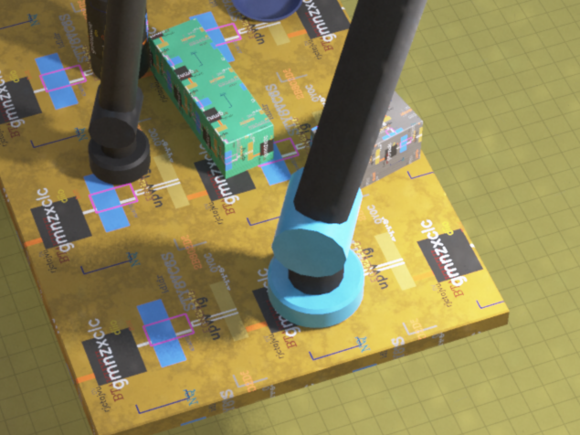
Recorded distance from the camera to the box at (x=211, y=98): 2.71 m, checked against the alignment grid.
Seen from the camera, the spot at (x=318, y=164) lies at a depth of 2.39 m.
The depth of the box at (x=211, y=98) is 2.71 m.
